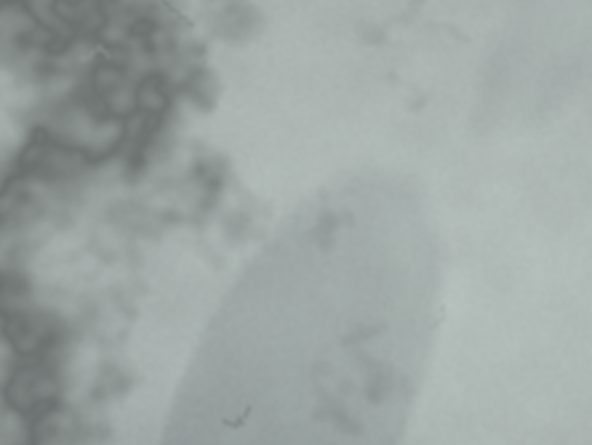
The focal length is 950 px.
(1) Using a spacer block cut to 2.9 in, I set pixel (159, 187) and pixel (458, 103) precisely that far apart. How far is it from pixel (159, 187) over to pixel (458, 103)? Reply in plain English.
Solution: The 3D distance between pixel (159, 187) and pixel (458, 103) comes to 2.9 in.
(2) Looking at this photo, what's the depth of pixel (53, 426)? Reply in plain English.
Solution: Relative to the camera, pixel (53, 426) sits at a depth of 7.9 in.
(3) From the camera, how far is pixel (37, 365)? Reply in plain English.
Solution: The range from the camera to pixel (37, 365) is 8 in.
